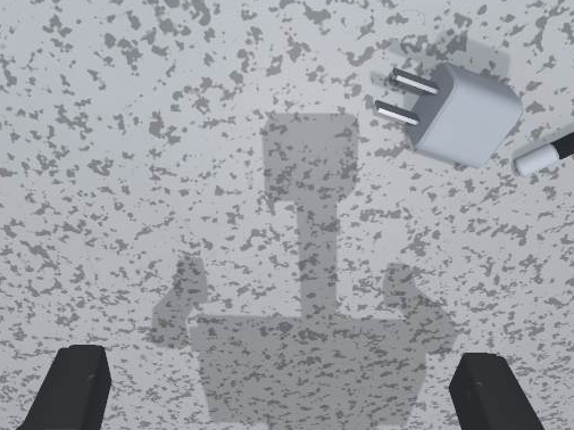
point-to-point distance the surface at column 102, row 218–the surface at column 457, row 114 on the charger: 14.9cm
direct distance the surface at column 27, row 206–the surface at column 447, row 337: 21.9cm
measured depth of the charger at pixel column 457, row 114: 18.3cm
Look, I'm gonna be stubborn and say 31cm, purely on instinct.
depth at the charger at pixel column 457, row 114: 18.3cm
